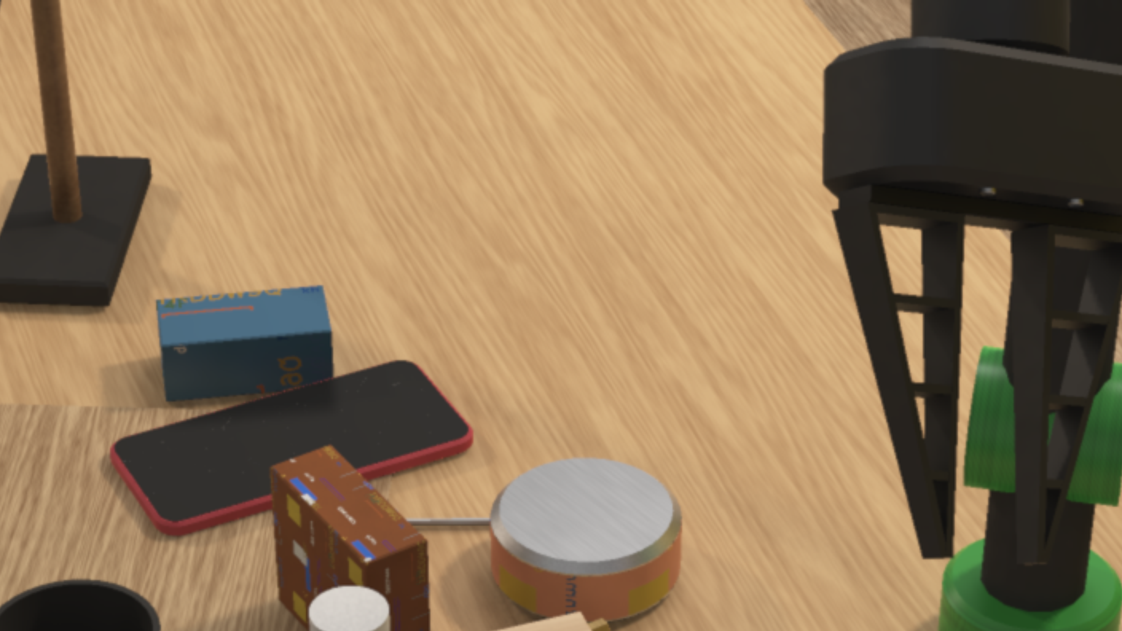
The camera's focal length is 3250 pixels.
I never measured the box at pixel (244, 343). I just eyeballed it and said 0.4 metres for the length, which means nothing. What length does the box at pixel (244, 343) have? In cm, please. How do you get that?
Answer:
Depth ≈ 155.5 cm
Opposite edges: (160, 350), (329, 335)
Size in the image = sqrt((329 - 160)^2 + (350 - 335)^2) = 170 px
Physical size = depth * size in the image / focal length = 155.5 * 170 / 3250 = 8.1 cm
